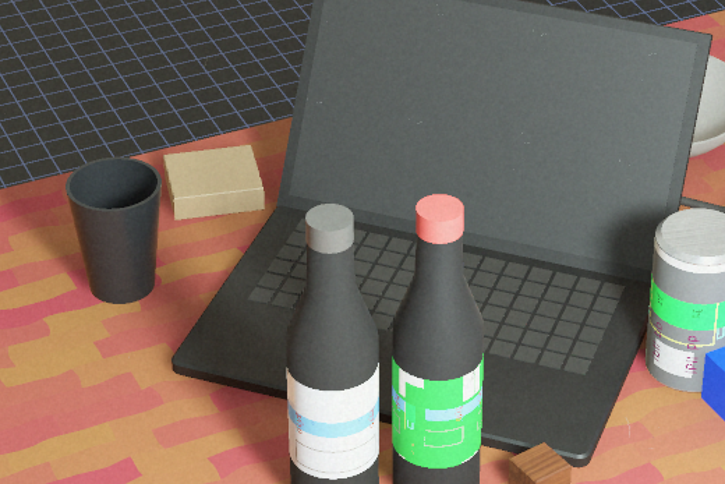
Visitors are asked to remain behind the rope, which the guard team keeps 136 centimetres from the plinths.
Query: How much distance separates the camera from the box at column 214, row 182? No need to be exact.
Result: 184 centimetres.
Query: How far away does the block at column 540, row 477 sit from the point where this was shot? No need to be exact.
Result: 154 centimetres.
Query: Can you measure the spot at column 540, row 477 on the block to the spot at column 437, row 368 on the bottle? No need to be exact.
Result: 12 centimetres.
